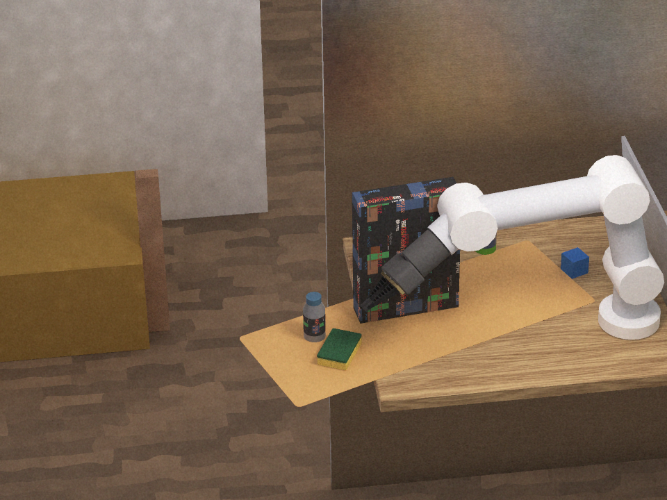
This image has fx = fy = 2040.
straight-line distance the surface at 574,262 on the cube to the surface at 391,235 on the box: 0.43 m
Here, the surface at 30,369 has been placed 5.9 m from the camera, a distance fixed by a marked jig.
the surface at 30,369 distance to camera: 5.9 m
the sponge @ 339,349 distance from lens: 4.31 m
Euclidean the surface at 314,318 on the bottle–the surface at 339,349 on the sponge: 0.09 m
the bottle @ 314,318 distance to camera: 4.34 m
